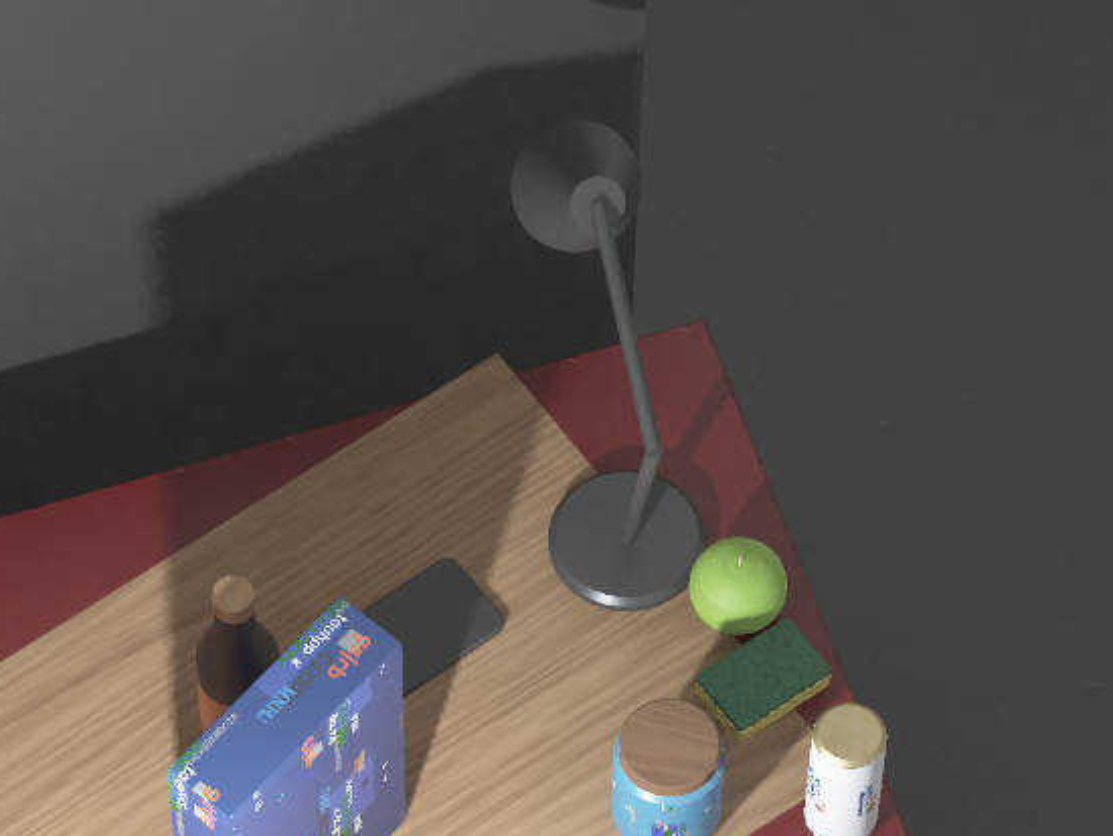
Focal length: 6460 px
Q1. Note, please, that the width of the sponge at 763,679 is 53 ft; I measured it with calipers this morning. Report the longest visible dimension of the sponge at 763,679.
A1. 0.3 ft.

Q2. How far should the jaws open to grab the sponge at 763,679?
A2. It looks closer to 0.2 ft, so I'd double-check that 53 ft.

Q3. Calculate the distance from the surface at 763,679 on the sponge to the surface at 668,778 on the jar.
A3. 0.5 ft.

